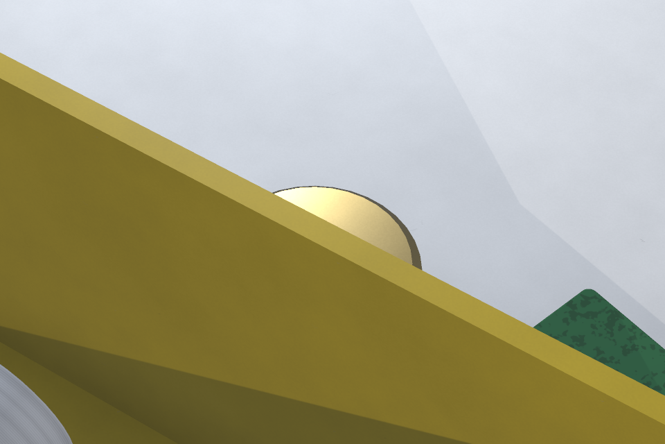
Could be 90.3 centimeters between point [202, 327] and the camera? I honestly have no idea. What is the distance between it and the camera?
78.7 centimeters.
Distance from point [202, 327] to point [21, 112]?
10 centimeters.
